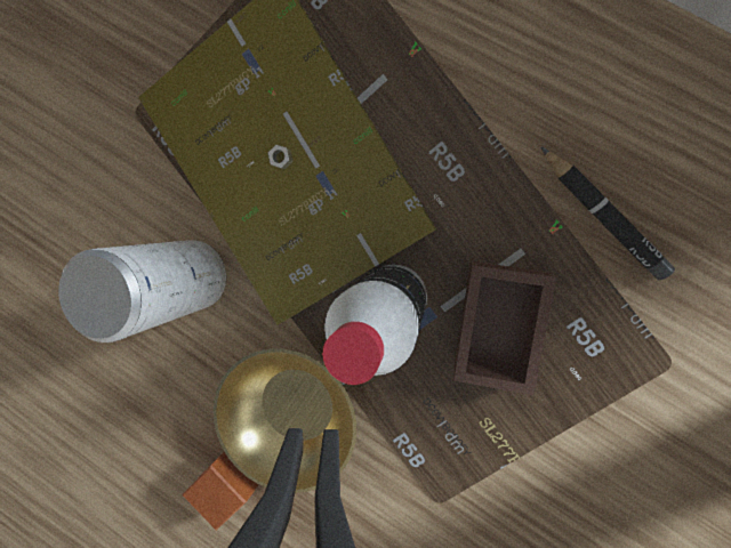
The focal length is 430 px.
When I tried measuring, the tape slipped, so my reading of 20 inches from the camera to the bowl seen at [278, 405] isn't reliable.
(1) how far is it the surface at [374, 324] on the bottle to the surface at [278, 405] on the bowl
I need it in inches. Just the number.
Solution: 9
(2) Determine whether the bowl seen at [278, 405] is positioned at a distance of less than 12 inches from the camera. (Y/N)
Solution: N
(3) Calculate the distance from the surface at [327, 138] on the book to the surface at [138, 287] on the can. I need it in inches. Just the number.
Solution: 7
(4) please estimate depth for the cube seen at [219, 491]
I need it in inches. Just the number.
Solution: 15
